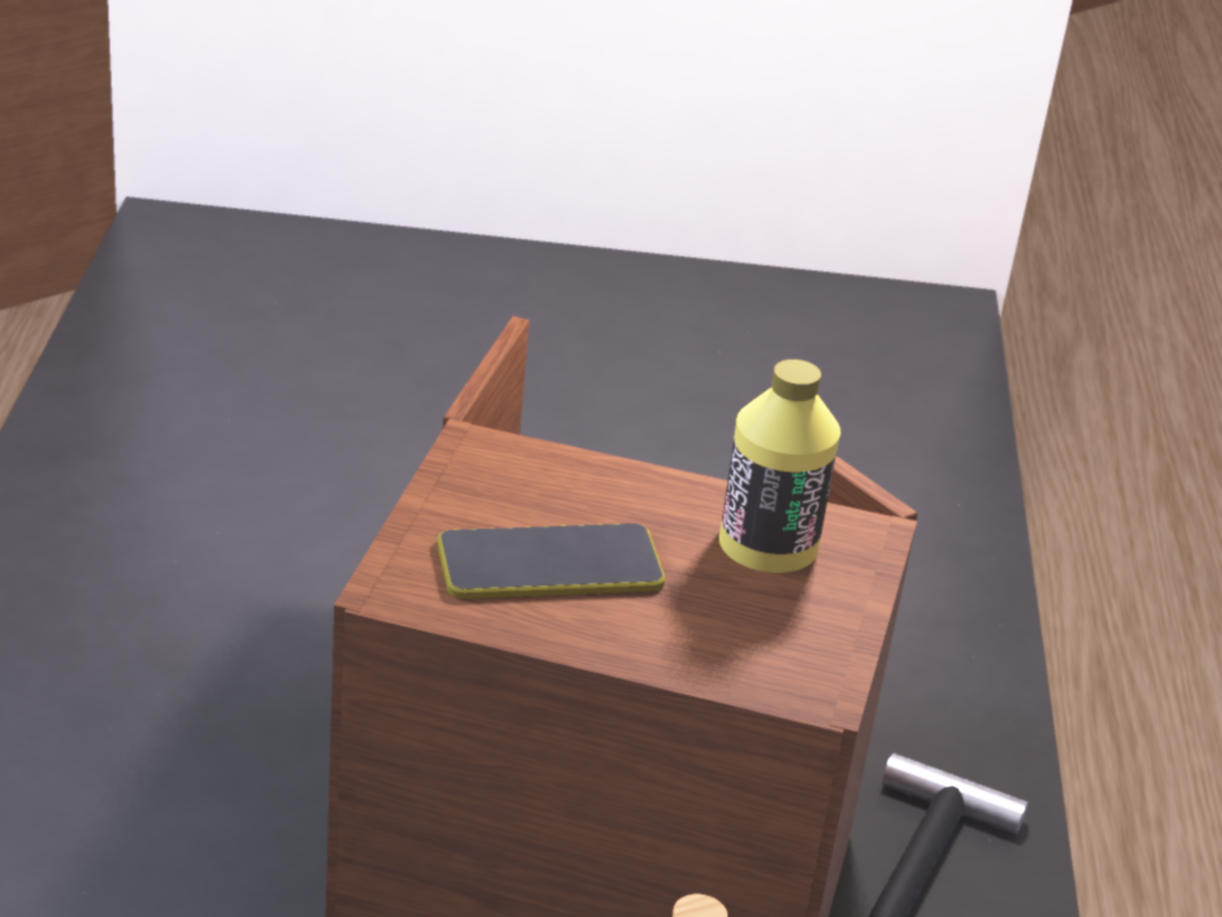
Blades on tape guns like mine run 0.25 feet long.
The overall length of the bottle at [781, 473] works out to 0.5 feet.
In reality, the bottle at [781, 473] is 0.2 feet wide.
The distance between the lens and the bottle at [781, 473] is 4.8 feet.
